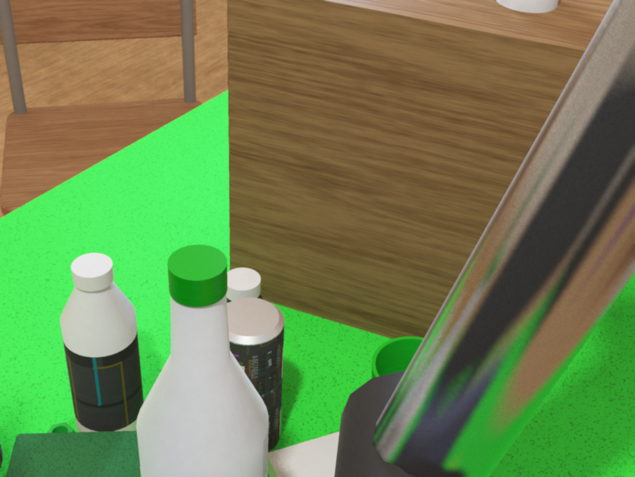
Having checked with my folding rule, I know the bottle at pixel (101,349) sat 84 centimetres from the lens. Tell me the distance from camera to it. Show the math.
Distance = 84.0 cm (as stated)
Answer: 84.0 cm
